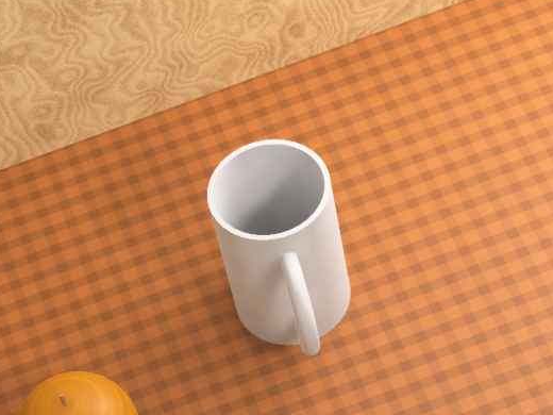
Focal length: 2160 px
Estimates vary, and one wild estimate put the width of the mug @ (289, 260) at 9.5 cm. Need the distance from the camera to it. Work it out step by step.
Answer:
True span ~ 6.5 cm
Endpoints: (224, 259), (341, 237)
Apparent span = sqrt((341 - 224)**2 + (259 - 237)**2) = 119 px
Distance from the camera = focal length * true span / apparent span = 2160 * 6.5 / 119 = 118.0 cm
